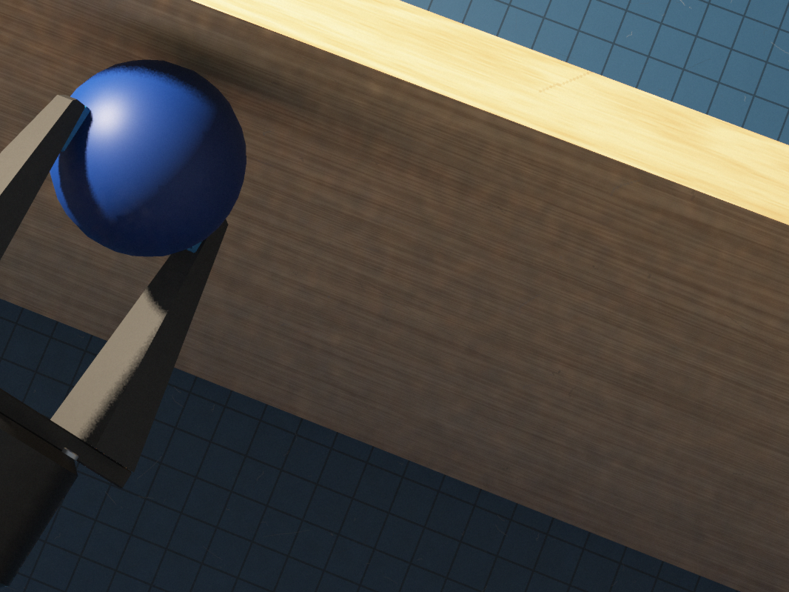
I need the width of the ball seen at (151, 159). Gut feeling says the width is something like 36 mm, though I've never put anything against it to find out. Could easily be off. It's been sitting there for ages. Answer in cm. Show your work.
Depth ~ 58.0 cm
Edges: (73, 137), (242, 184)
Apparent size = sqrt((242 - 73)**2 + (184 - 137)**2) = 175 px
Focal length ~ 2070 px
Actual size = depth * apparent size / focal length = 58.0 * 175 / 2070 = 4.9 cm
